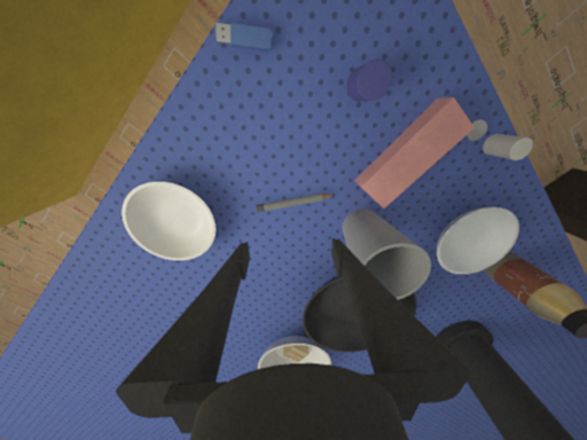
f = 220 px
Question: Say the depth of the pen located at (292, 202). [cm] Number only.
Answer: 25.1

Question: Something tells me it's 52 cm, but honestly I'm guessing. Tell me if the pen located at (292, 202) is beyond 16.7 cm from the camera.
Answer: yes

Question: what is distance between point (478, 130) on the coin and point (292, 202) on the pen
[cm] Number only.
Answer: 21

